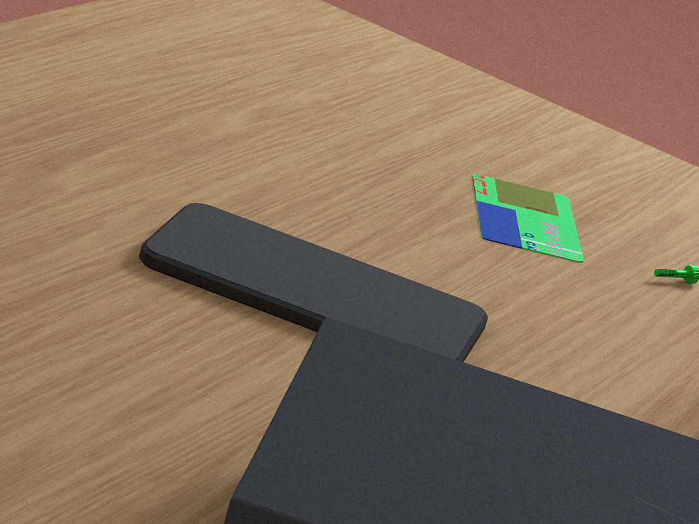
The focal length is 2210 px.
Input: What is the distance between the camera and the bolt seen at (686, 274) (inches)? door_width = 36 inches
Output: 44.7 inches.
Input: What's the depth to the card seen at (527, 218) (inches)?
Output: 45.6 inches.
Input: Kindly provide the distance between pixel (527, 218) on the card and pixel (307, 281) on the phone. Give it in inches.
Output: 7.8 inches.
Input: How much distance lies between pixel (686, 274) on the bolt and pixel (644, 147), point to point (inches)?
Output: 7.6 inches.
